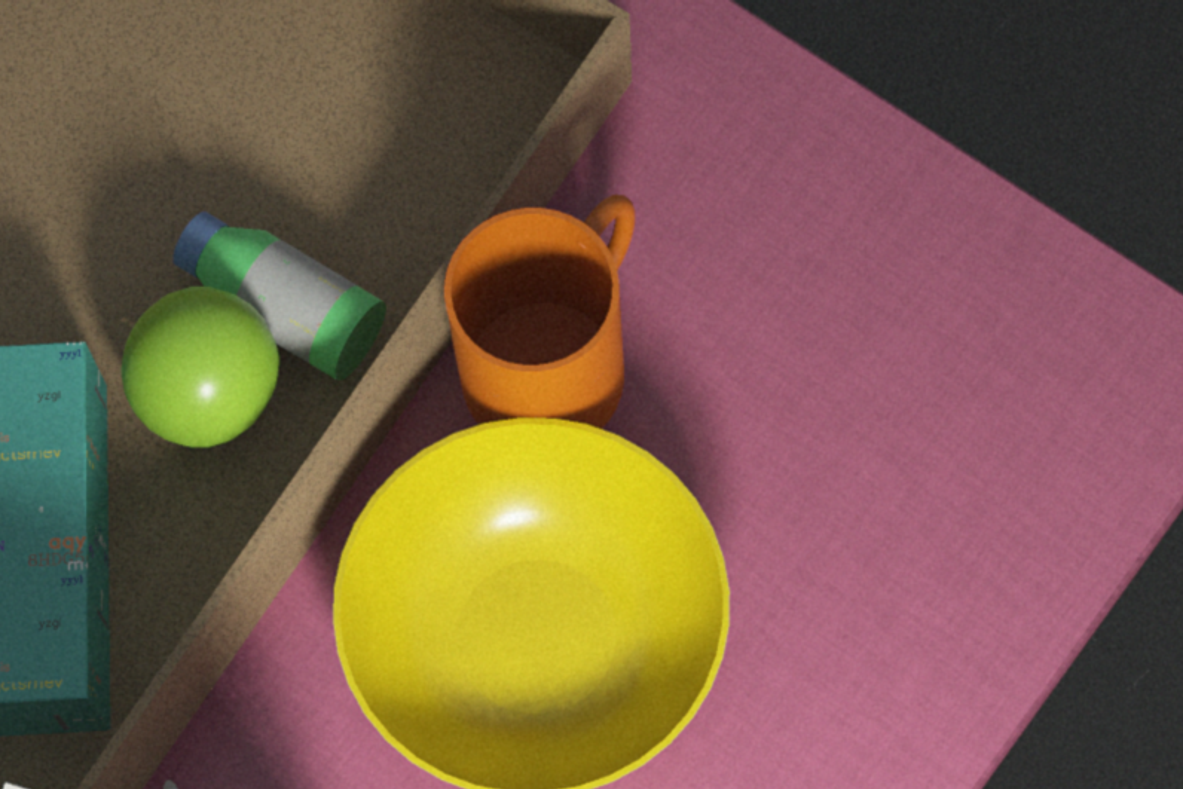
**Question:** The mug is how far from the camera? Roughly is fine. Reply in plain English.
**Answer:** 1.6 m from the camera.

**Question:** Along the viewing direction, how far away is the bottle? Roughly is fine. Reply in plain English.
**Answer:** Around 1.6 m.

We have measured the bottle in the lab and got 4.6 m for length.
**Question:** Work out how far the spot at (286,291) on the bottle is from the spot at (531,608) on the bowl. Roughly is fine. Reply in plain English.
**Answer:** ~0.2 m

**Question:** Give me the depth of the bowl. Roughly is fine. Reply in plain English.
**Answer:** I'd estimate 1.6 m.

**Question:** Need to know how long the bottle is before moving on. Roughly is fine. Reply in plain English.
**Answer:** About 0.1 m, going by the photo. Is 4.6 m a typo?

